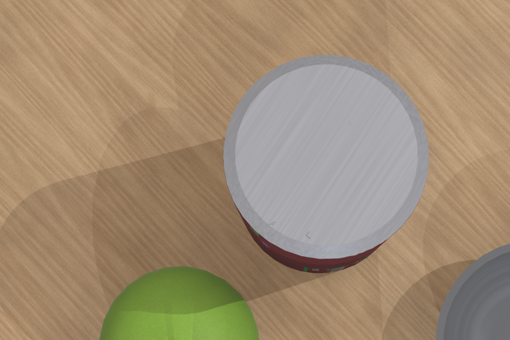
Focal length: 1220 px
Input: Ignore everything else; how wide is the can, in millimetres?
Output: 67 mm
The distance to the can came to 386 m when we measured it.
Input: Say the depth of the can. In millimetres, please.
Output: About 386 mm, going by the photo. Is 386 m a typo?
